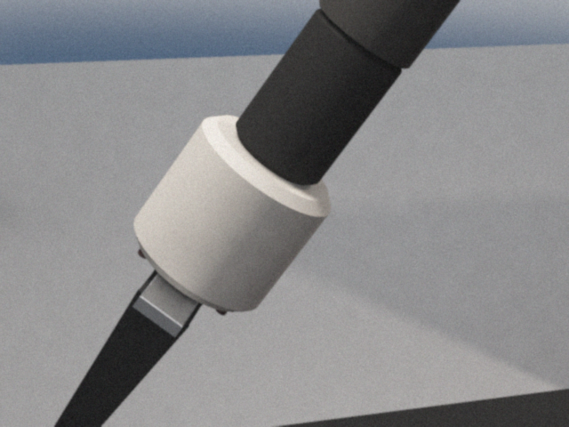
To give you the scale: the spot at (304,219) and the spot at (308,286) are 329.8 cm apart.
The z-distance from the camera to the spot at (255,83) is 615 cm.
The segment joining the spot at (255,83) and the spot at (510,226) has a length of 204.8 cm.
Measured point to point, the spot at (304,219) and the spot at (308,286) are 329.8 cm apart.
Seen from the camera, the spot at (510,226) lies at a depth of 447.6 cm.
